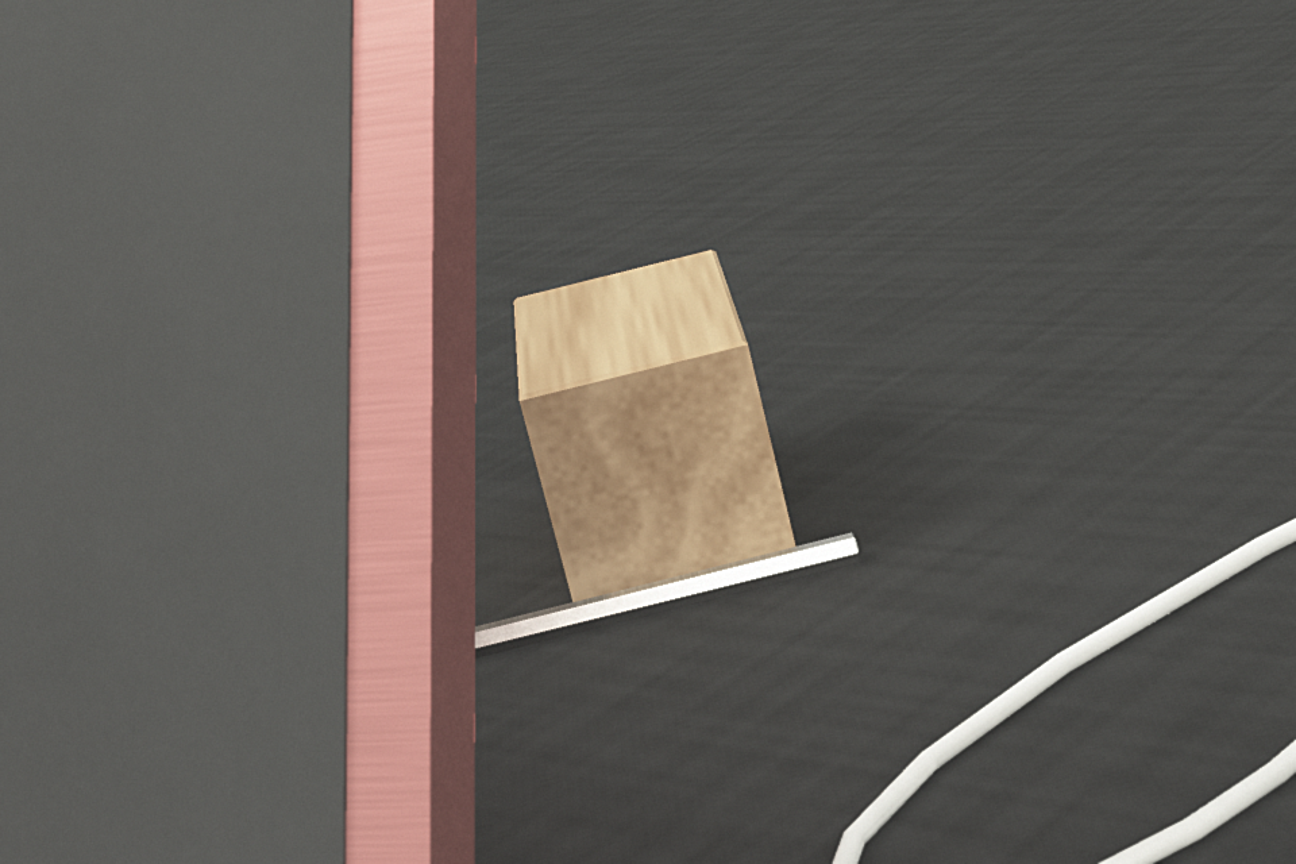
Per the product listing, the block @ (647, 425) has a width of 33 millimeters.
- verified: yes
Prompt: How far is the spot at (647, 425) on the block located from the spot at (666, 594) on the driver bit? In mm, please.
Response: ~24 millimeters

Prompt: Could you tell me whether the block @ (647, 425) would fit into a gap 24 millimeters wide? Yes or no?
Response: no

